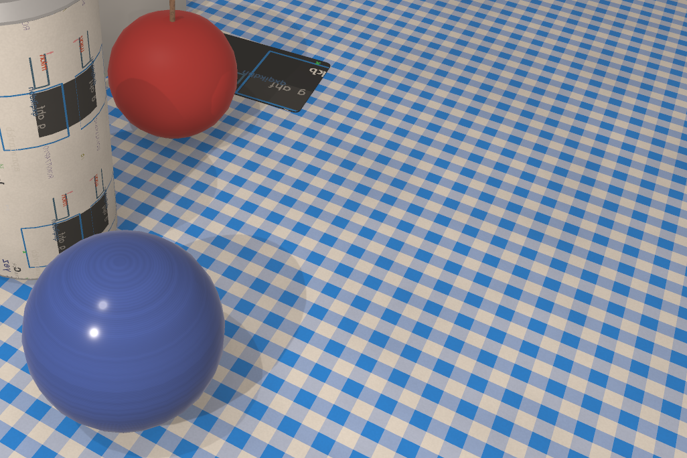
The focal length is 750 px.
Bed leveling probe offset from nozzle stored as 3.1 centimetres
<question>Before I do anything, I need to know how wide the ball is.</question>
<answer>6.3 centimetres</answer>
